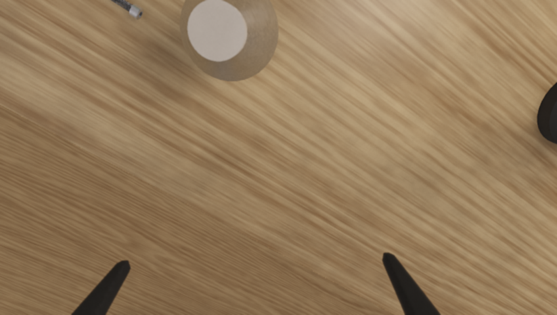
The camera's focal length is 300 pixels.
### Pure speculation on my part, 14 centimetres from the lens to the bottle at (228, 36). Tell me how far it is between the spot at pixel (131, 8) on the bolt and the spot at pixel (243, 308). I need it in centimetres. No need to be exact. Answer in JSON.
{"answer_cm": 138}

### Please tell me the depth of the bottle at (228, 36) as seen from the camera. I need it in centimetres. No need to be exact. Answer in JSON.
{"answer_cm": 16}

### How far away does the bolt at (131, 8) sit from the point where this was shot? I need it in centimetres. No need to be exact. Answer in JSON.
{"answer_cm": 29}

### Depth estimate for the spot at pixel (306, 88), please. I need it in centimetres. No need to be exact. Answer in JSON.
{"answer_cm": 33}

